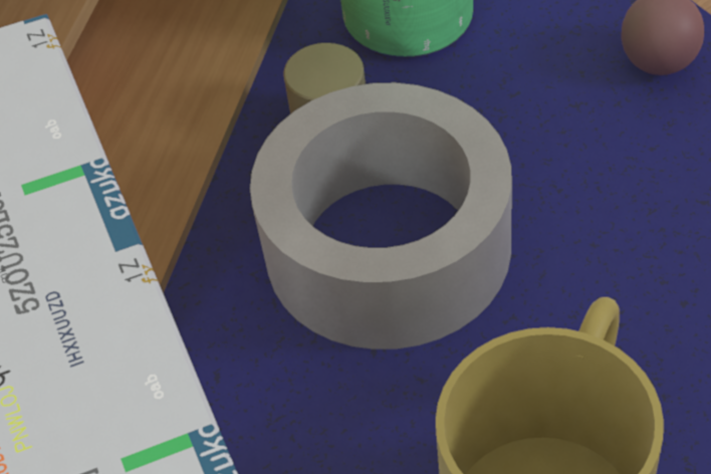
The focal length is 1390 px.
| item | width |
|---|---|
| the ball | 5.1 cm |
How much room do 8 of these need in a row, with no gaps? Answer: It works out to 40.8 cm.
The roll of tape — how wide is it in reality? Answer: 14 cm
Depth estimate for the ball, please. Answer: Depth: 85.8 cm.
